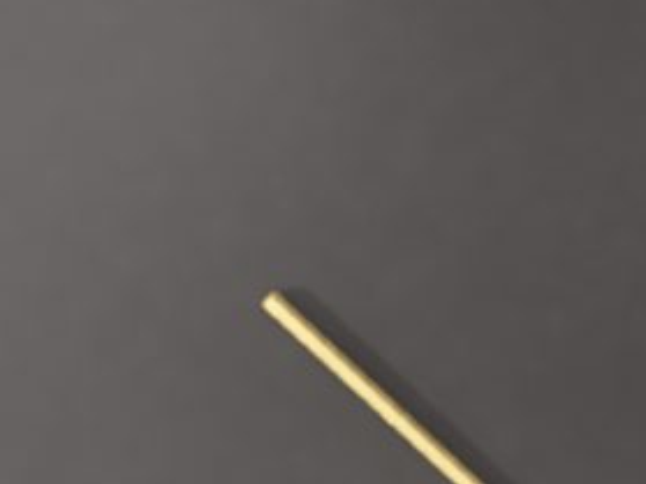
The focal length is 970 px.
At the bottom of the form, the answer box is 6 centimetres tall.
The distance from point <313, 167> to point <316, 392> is 4 centimetres.
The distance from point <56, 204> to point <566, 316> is 10 centimetres.
